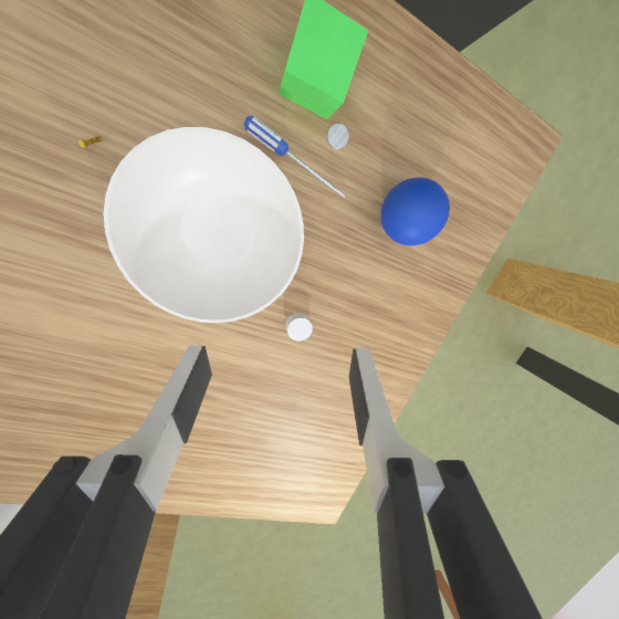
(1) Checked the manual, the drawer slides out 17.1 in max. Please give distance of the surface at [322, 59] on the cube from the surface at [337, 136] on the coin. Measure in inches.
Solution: Around 2.7 in.
